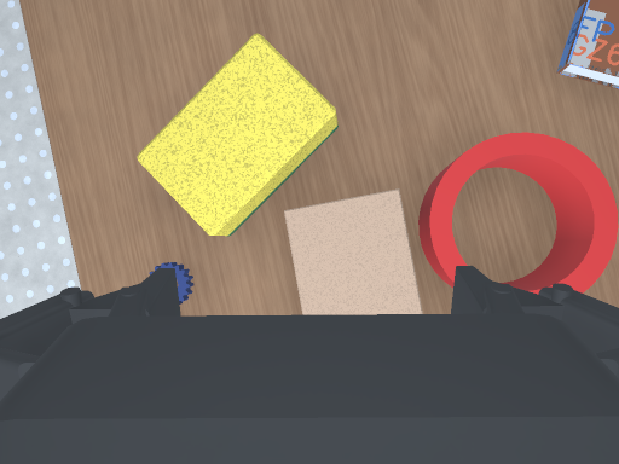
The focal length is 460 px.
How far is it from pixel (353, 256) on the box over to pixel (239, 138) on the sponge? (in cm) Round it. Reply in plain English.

Roughly 10cm in a straight line.

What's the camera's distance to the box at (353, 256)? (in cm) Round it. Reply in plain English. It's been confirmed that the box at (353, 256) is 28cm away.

That's 28cm.

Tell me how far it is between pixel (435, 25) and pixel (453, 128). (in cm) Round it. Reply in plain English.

Straight line: 7cm.

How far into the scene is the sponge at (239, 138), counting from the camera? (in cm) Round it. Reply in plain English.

29cm from the camera.

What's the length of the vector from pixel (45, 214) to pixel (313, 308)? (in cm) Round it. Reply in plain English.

I get 123cm.

